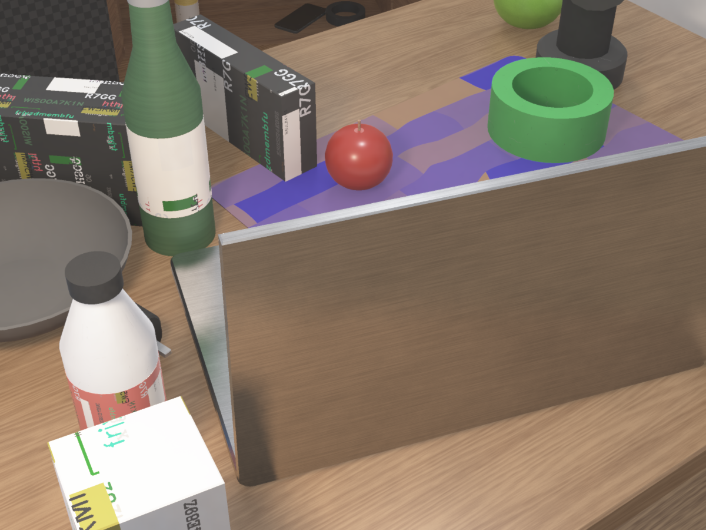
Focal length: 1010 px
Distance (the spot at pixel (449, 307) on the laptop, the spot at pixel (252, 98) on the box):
38.4 centimetres
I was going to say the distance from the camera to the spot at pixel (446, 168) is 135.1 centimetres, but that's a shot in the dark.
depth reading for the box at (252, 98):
89.9 centimetres
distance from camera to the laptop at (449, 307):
58.8 centimetres
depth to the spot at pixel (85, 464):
50.7 centimetres
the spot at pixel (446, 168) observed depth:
93.6 centimetres
